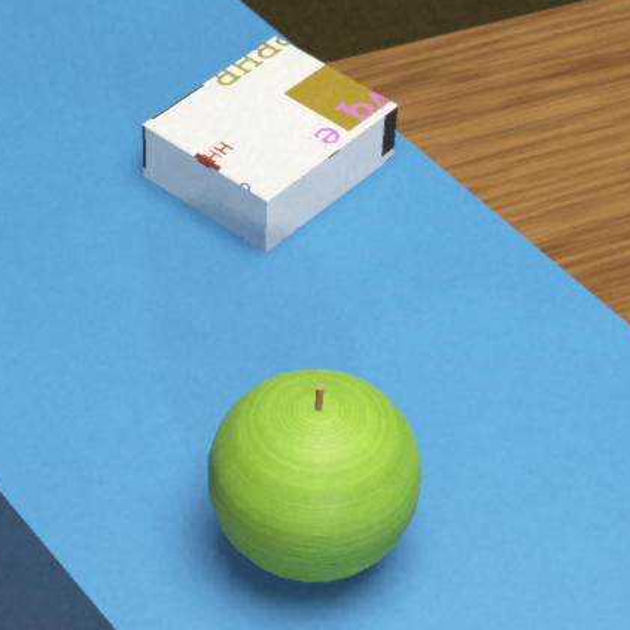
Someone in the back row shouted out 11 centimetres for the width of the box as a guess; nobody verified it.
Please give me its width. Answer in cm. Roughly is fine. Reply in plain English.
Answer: About 9 centimetres across.
